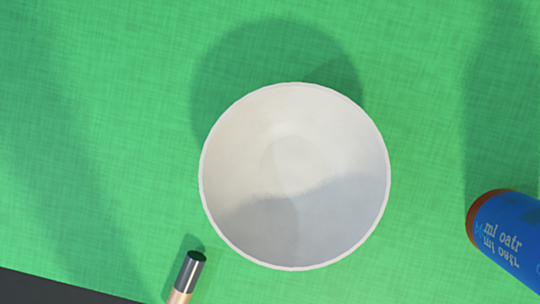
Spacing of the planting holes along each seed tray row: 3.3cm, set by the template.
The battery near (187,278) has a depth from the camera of 36.4cm.
